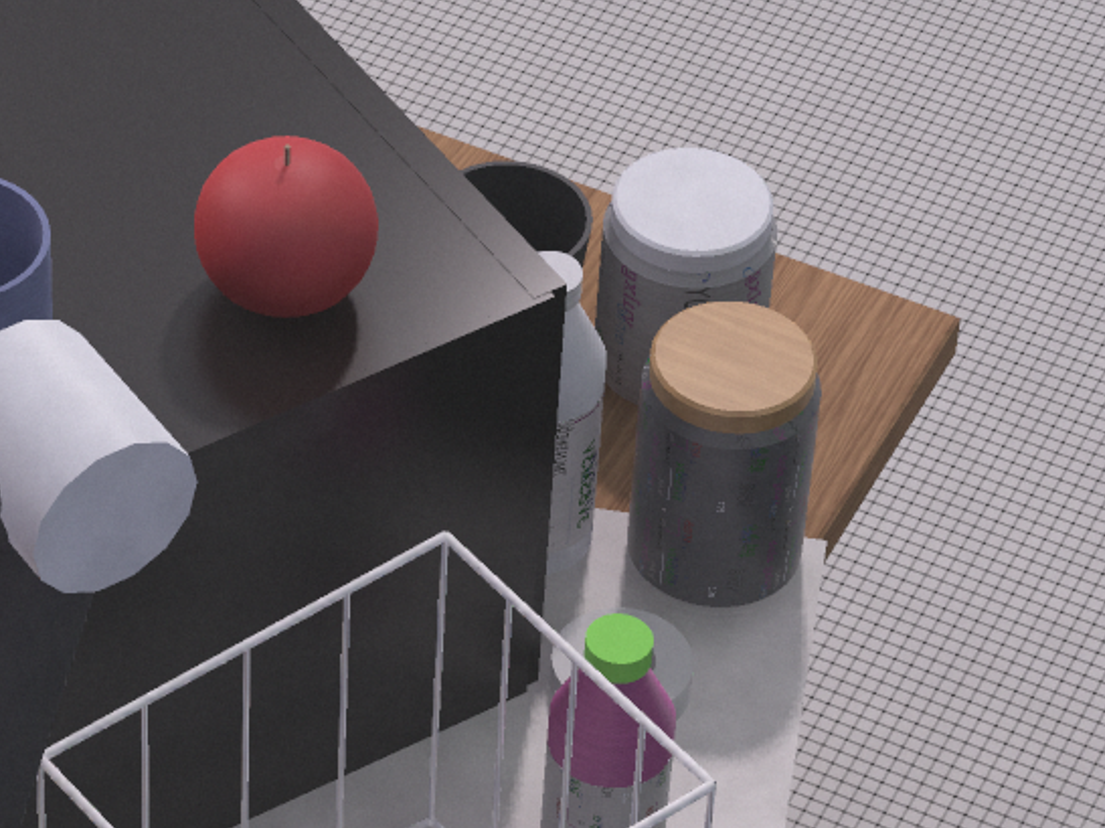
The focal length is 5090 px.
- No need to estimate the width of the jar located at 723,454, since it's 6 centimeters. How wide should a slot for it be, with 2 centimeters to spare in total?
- 8 centimeters
